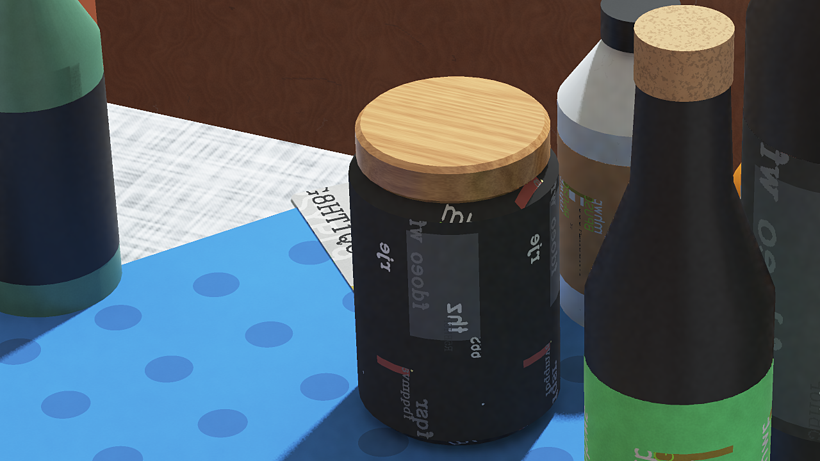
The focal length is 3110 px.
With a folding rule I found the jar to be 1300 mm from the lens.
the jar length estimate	159 mm
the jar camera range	1300 mm
